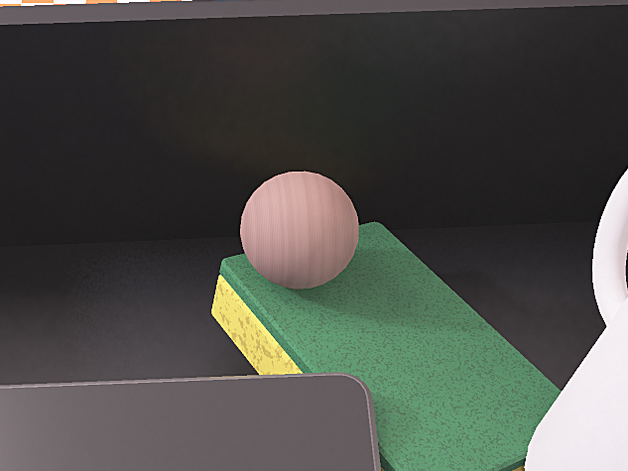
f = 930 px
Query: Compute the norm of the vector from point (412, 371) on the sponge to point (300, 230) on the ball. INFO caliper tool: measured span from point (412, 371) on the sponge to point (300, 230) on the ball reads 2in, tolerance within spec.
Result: 2in
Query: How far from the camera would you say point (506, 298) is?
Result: 13in
